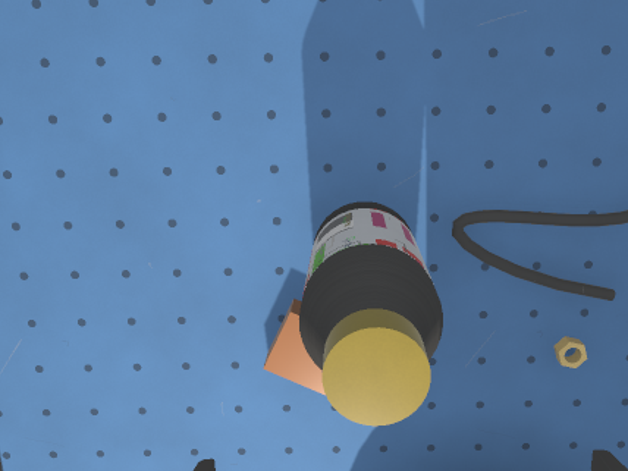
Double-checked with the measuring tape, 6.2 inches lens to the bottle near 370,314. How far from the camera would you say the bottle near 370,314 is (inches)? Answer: 6.2 inches
